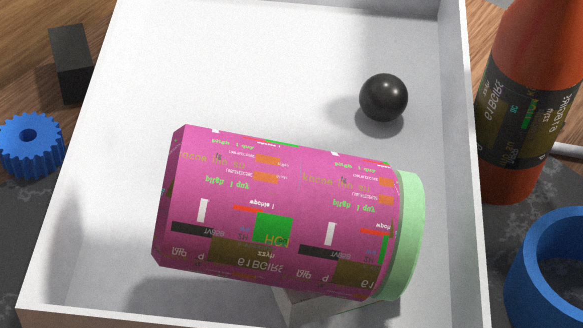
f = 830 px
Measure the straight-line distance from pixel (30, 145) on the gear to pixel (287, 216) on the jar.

About 24 cm apart.

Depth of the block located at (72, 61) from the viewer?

Maybe 63.8 cm.

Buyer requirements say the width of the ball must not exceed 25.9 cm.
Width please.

Somewhere near 3.7 cm.

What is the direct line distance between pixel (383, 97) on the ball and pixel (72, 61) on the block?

Roughly 23.9 cm.

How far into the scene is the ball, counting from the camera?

The depth is 61.9 cm.

